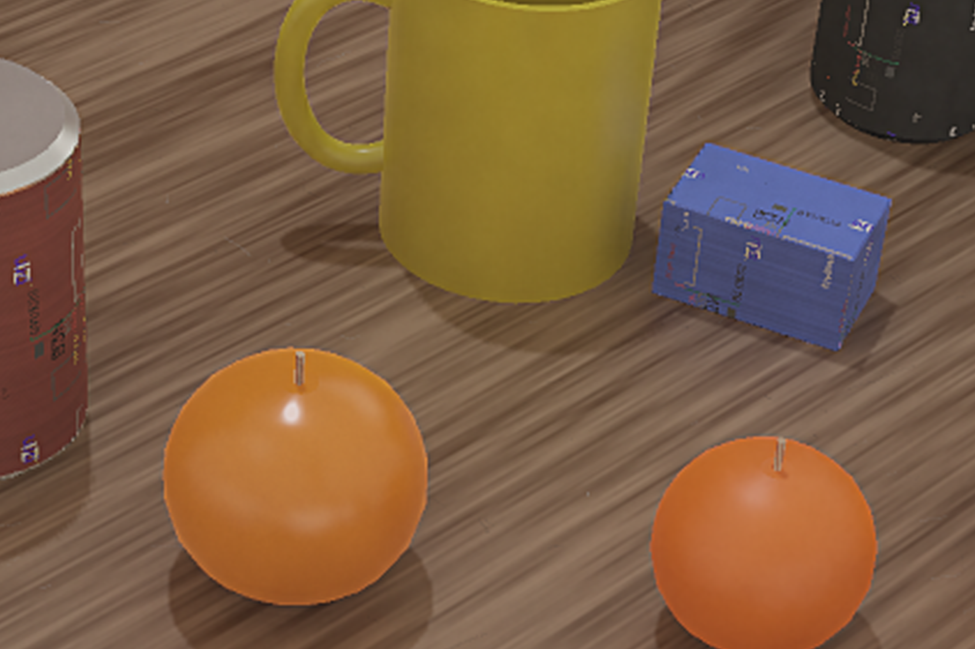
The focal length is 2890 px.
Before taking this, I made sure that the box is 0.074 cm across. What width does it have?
Roughly 0.074 m. The 0.074 cm figure must have the wrong number or unit.

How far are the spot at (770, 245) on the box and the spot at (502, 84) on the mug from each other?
Close to 0.105 m.

